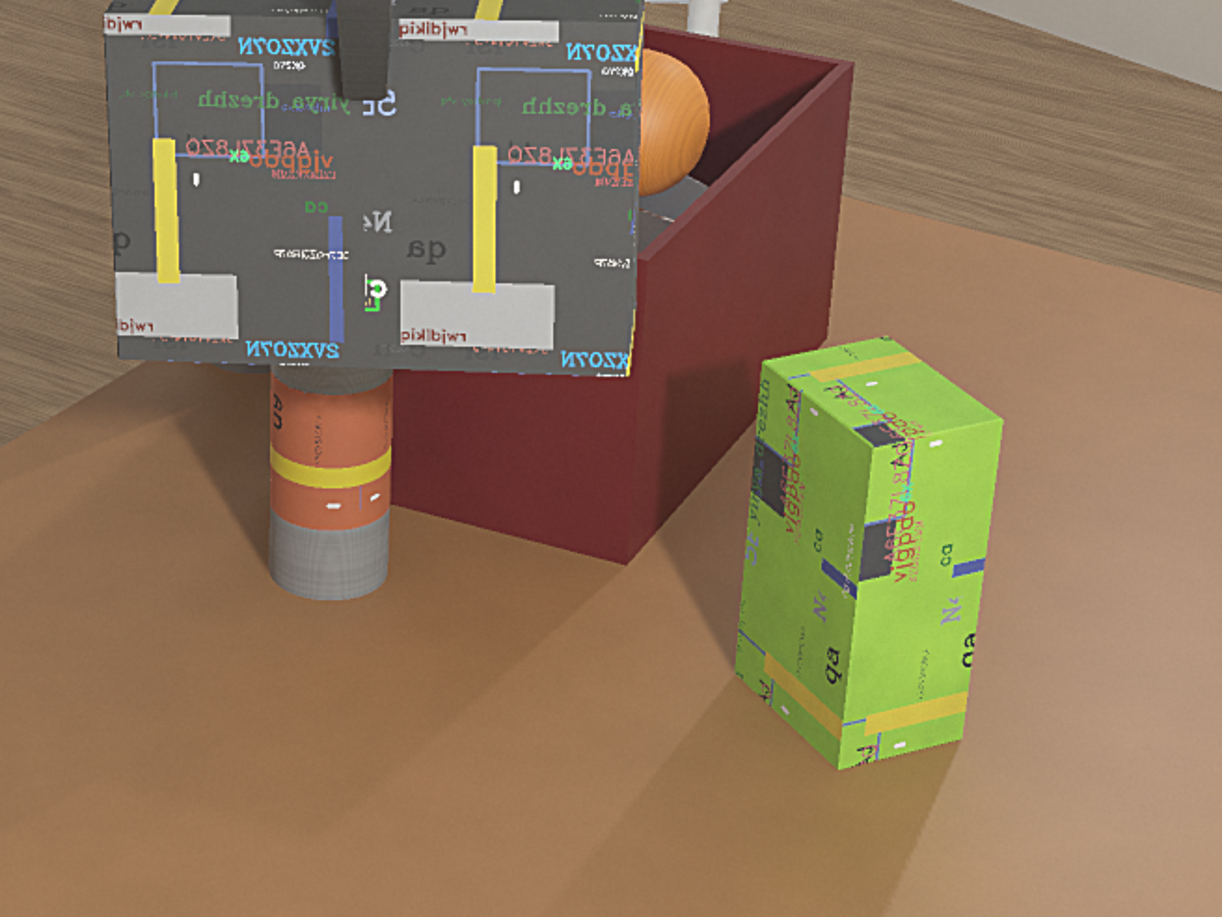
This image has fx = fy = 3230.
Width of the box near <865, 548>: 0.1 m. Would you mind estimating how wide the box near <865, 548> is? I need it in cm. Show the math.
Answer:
Physical size ≈ 10.0 cm (as stated)
There's nothing to calculate: the width is 10.0 cm.
